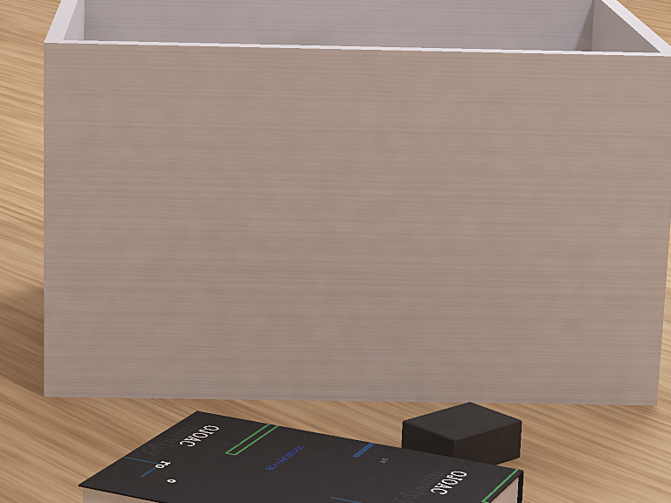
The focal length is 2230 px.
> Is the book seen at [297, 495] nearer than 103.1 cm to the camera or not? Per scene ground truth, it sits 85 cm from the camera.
yes
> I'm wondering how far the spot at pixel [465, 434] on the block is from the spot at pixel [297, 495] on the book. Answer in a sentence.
The spot at pixel [297, 495] on the book and the spot at pixel [465, 434] on the block are 10.4 cm apart.
